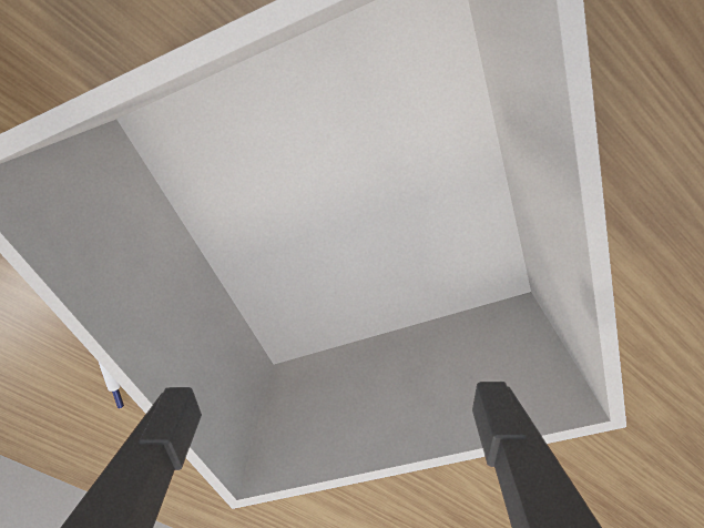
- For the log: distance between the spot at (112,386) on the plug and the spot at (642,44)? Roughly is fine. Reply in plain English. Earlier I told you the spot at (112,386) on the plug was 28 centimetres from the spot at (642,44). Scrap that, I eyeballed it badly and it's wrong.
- The Euclidean distance from the spot at (112,386) on the plug to the spot at (642,44) measures 32 centimetres.
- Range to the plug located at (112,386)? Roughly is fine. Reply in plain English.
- Along the camera's viewing axis, the plug located at (112,386) is 26 centimetres out.
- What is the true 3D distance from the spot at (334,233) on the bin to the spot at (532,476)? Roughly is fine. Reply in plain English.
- Measured in 3D, the distance from the spot at (334,233) on the bin to the spot at (532,476) is 14 centimetres.
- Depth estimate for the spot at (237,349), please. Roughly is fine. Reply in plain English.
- The spot at (237,349) has a depth from the camera of 22 centimetres.
